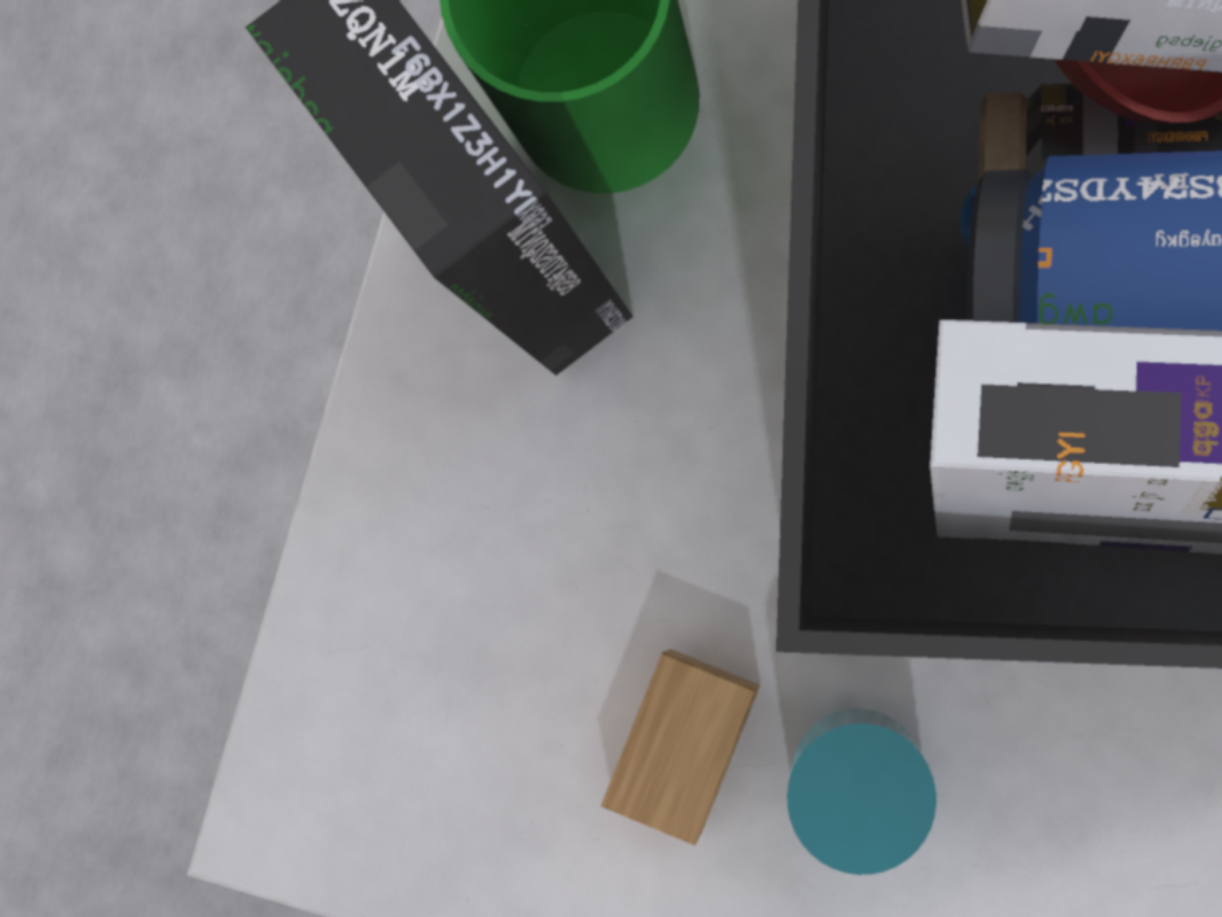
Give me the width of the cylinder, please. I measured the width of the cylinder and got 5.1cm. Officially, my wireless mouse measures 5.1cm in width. 5.1cm
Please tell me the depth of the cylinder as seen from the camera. around 50.1cm
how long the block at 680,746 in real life around 6.3cm
